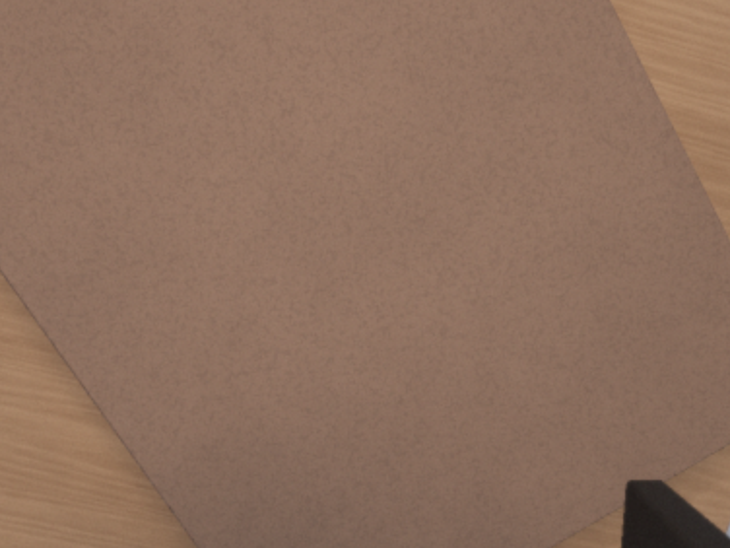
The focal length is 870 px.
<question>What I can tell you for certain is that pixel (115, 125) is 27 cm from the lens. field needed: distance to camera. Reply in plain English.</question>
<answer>That's 27 cm.</answer>
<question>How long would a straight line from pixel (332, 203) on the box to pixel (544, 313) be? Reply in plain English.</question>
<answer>8.2 cm</answer>
